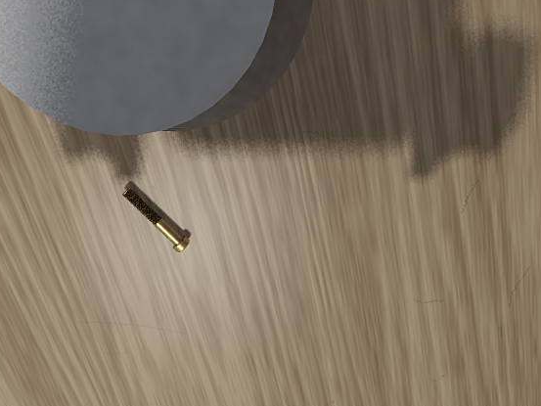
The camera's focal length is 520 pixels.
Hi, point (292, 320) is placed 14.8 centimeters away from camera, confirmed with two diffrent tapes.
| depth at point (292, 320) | 14.8 centimeters |
